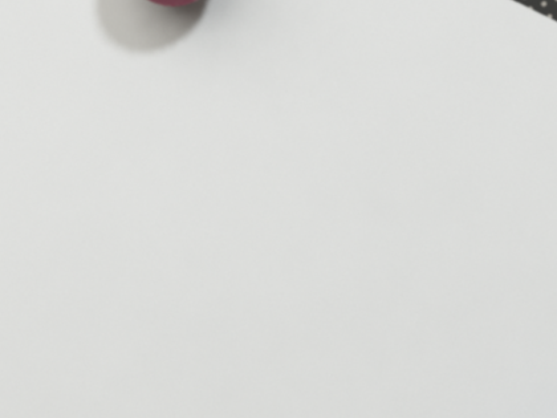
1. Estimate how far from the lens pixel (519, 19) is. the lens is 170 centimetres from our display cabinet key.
101.1 centimetres.
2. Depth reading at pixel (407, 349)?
97.9 centimetres.
